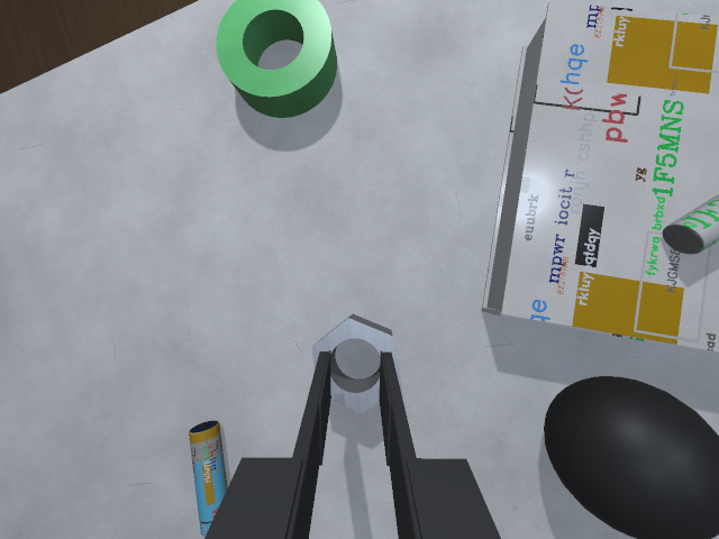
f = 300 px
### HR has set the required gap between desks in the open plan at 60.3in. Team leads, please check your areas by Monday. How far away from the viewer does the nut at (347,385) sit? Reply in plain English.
Approximately 5.7in.

